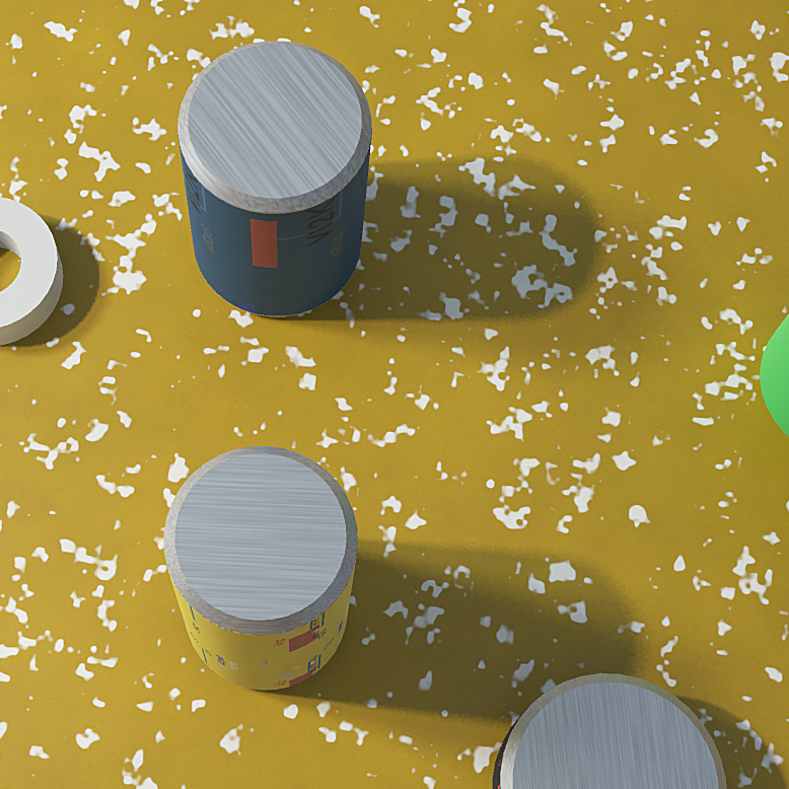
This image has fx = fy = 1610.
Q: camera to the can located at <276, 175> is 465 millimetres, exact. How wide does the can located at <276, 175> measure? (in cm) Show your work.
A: Depth ≈ 46.5 cm (your figure)
Opposite edges: (184, 178), (367, 178)
Apparent span = 367 - 184 = 183 px
Real span = depth × apparent span / focal length = 46.5 × 183 / 1610 = 5.3 cm
